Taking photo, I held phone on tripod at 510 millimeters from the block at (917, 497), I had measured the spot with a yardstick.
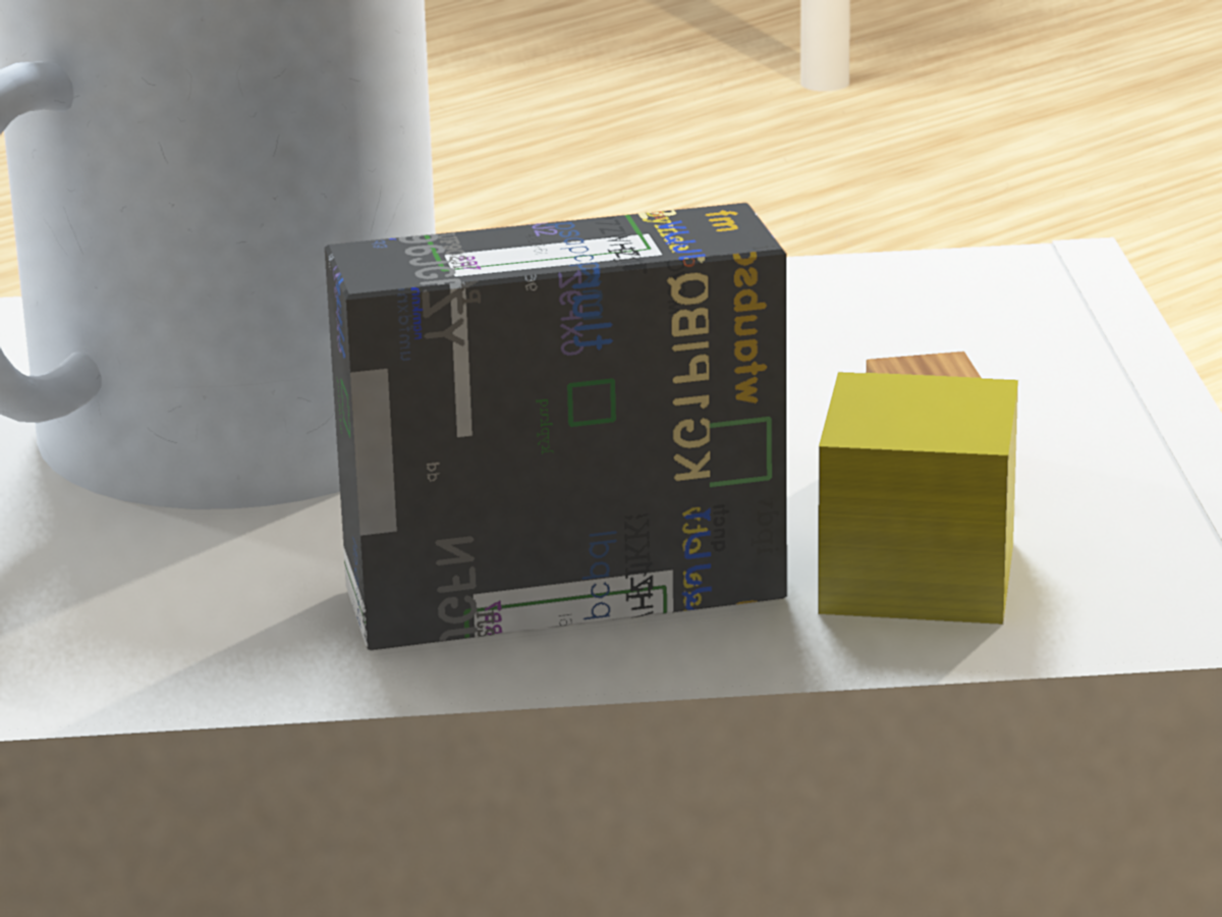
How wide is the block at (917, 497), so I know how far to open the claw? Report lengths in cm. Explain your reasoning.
Depth = 51.0 cm, as given
Endpoints: (818, 493), (1014, 502)
Size in pixels = √((1014 - 818)² + (502 - 493)²) = 196 px
Focal length ≈ 3290 px
True size = depth · size in pixels / focal length = 51.0 · 196 / 3290 = 3.0 cm
